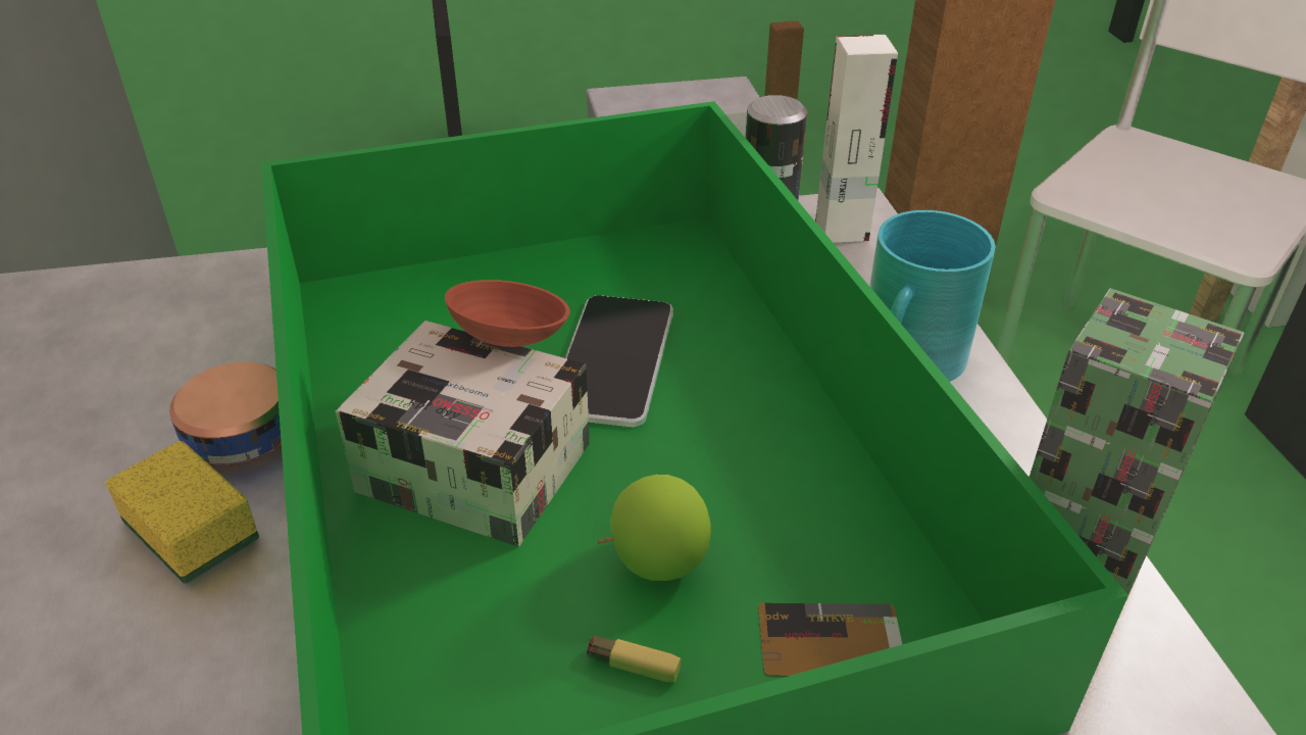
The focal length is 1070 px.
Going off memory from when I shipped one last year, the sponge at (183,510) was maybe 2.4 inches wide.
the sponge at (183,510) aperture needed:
2.5 inches
